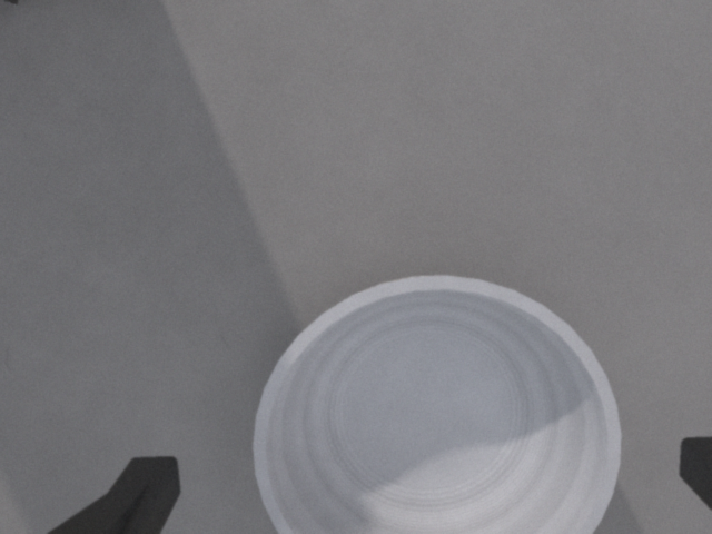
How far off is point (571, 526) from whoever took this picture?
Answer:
15.6 cm or so.
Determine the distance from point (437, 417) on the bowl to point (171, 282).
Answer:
They're about 7.9 cm apart.
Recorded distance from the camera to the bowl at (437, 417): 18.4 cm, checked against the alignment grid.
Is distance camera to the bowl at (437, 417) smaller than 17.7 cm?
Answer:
no
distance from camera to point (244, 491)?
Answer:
The camera is 19.5 cm from point (244, 491).
